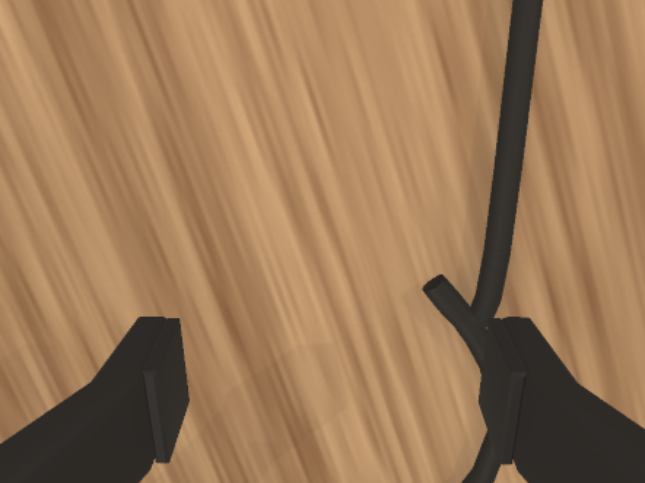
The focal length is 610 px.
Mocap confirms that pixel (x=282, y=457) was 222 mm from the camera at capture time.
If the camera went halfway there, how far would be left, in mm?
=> 111
